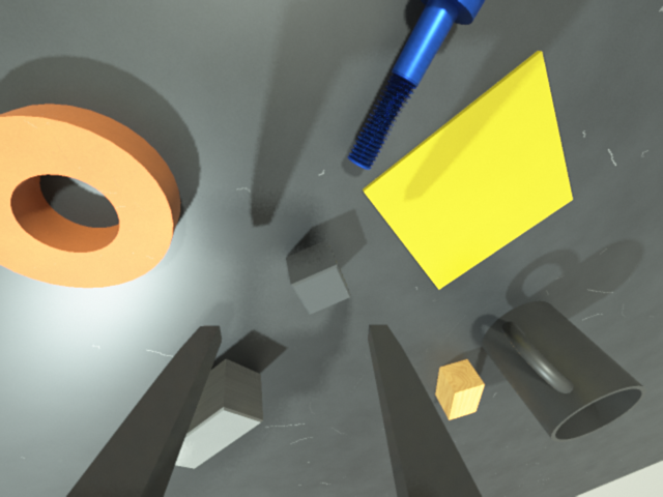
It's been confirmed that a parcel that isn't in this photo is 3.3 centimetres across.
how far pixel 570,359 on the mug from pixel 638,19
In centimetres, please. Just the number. 19.1
